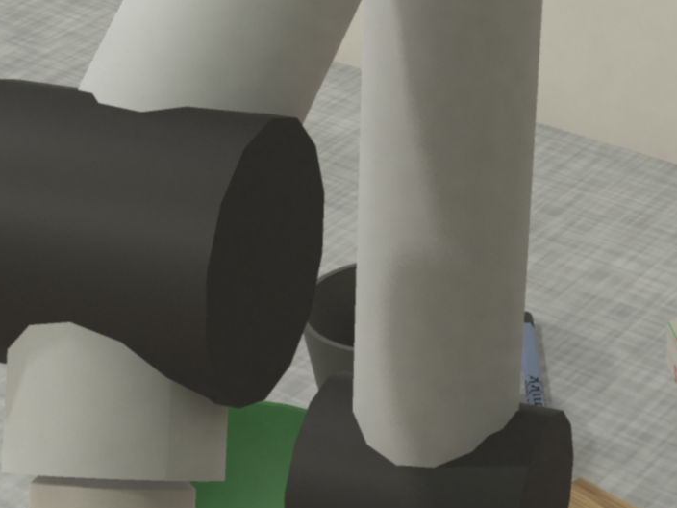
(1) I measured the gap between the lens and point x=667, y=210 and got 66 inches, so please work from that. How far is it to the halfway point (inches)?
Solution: 33 inches
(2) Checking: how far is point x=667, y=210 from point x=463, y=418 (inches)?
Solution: 28 inches
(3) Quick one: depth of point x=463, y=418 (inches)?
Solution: 39.6 inches
